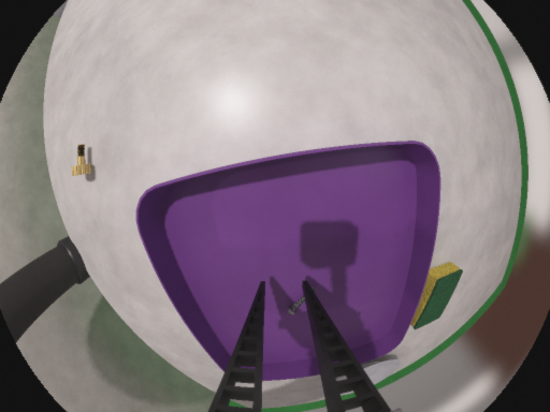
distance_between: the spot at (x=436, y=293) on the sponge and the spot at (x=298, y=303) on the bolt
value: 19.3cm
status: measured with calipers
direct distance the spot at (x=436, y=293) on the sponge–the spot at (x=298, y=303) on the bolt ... 19.3cm
